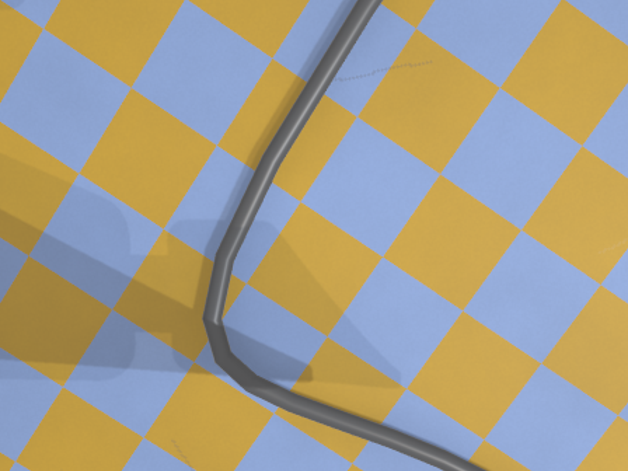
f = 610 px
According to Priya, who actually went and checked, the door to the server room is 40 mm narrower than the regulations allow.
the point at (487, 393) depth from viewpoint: 176 mm
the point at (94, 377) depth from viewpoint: 175 mm
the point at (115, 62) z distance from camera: 167 mm
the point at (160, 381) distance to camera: 175 mm
